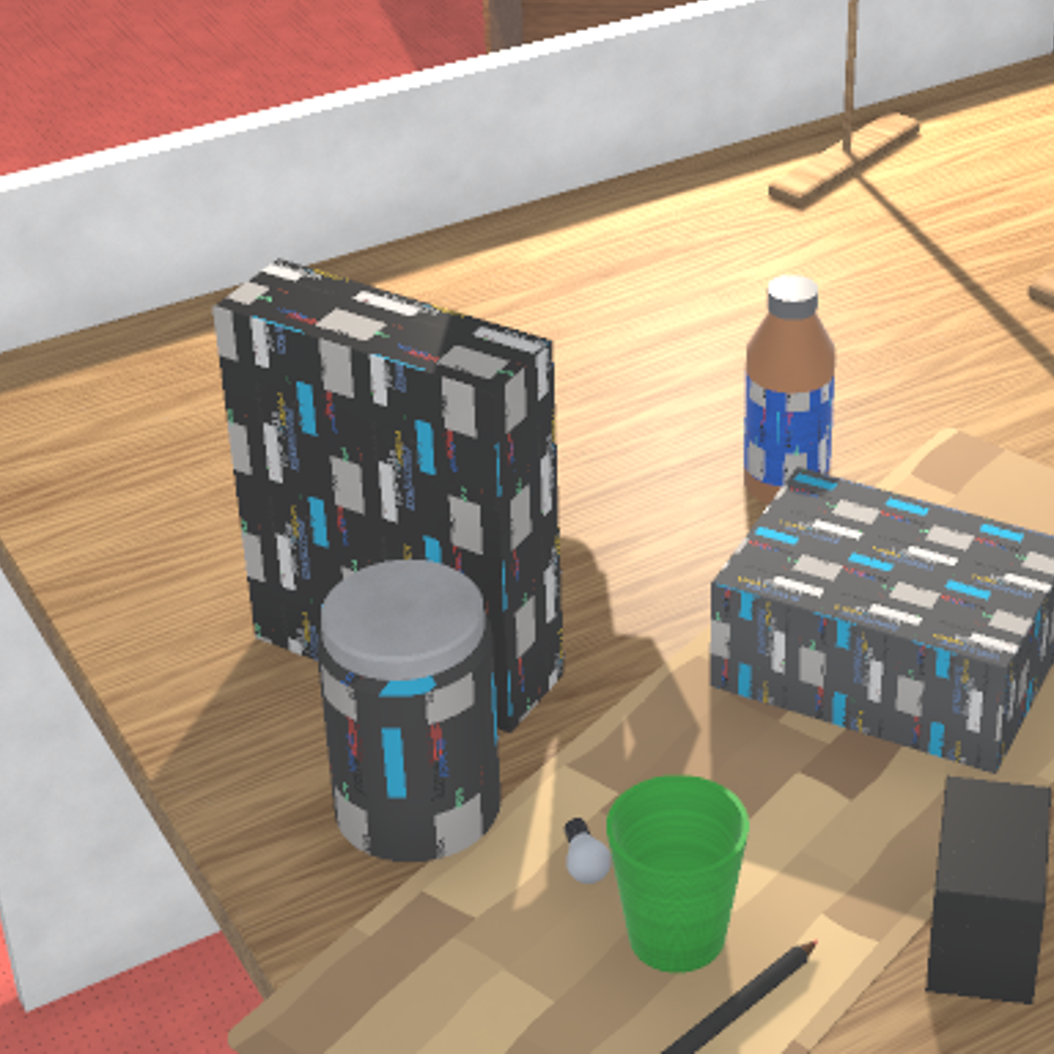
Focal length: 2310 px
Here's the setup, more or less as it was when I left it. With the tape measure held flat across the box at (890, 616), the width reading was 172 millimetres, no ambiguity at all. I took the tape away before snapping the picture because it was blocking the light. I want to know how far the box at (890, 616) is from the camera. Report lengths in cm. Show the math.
True span: about 17.2 cm (given)
Edges: (727, 563), (1052, 663)
Span in the image = sqrt((1052 - 727)^2 + (663 - 563)^2) = 340 px
Depth = focal length * true span / span in the image = 2310 * 17.2 / 340 = 116.9 cm
